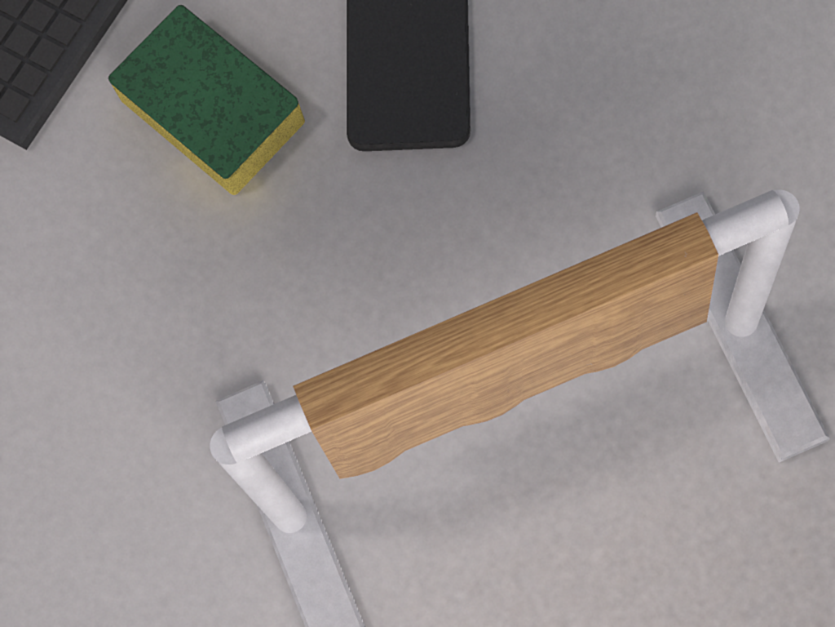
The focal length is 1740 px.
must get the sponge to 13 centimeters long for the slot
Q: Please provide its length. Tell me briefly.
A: It's about 10.4 centimeters long.
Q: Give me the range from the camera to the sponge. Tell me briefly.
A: That's 102.7 centimeters.
